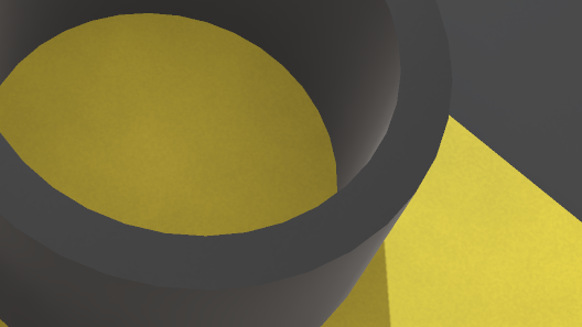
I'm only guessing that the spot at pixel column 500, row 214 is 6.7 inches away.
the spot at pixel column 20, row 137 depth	10.1 inches.
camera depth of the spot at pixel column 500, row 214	10.7 inches.
